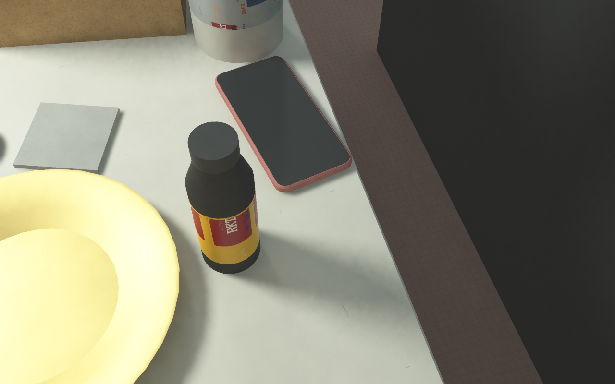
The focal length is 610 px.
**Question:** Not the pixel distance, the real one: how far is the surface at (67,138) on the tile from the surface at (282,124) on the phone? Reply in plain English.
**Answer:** Looks like 7.2 in.

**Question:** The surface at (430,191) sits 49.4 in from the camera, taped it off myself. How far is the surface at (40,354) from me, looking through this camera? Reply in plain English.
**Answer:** That's 16.2 in.

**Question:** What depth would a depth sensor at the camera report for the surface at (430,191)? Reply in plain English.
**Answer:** That's given as 49.4 in.

